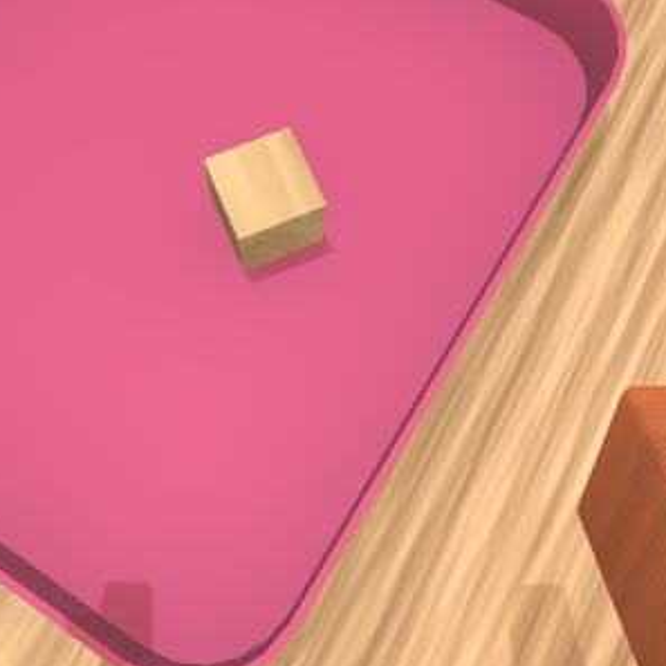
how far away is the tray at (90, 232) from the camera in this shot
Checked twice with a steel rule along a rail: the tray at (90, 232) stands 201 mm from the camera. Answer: 201 mm.
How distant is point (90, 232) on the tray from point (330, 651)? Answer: 121 mm.
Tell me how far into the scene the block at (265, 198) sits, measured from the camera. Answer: 182 mm.
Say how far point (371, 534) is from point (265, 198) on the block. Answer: 85 mm.
